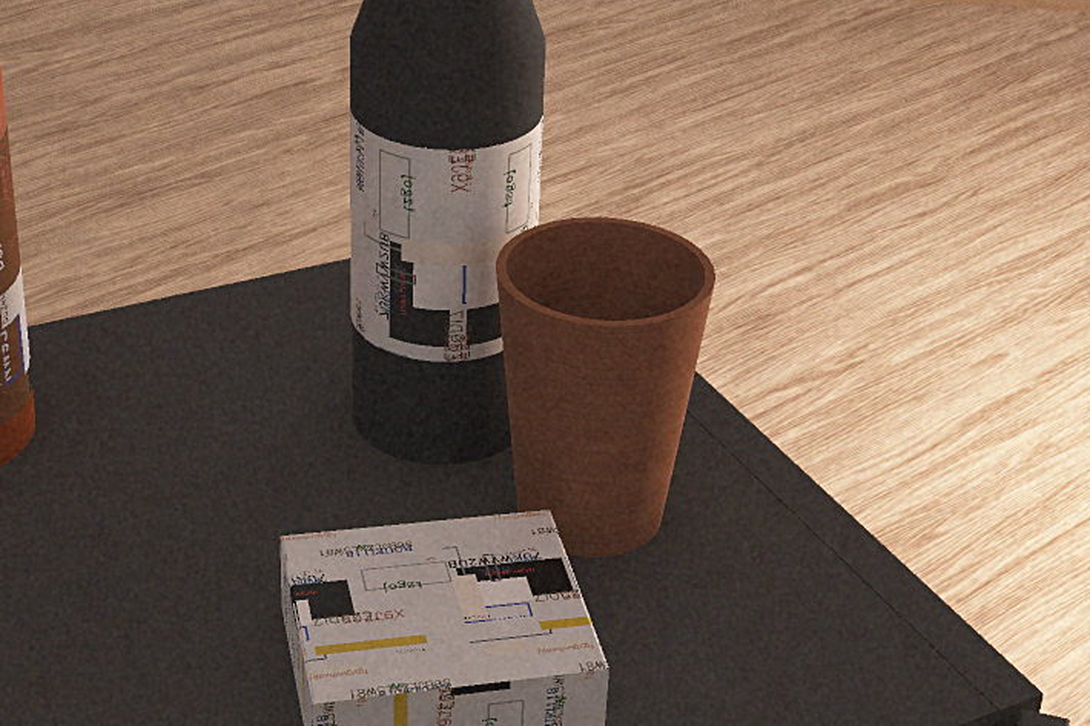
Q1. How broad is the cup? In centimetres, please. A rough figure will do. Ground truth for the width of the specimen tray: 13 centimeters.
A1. approximately 6 centimeters

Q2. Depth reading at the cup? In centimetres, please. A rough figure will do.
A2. approximately 63 centimeters

